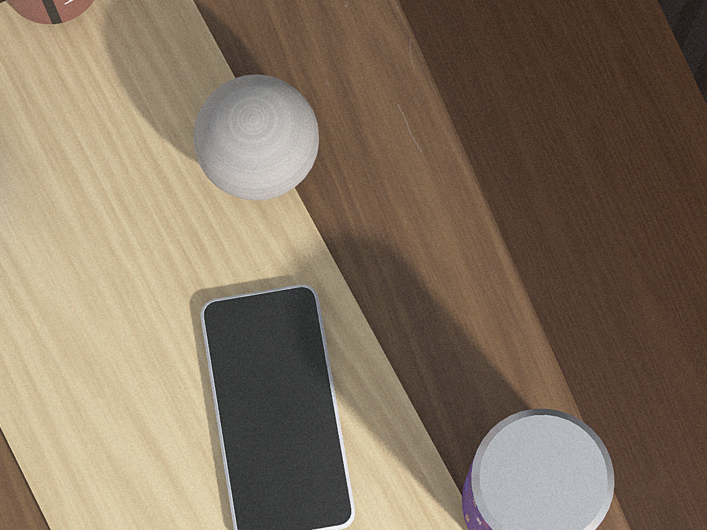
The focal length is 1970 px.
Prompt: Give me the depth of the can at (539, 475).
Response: 101.7 centimetres.

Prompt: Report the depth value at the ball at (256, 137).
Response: 110.1 centimetres.

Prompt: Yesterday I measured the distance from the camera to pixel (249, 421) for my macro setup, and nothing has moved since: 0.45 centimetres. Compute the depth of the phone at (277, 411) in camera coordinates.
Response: 112.9 centimetres.

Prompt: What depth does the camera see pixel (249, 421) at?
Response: About 112.7 centimetres, going by the photo. Is 0.45 centimetres a typo?

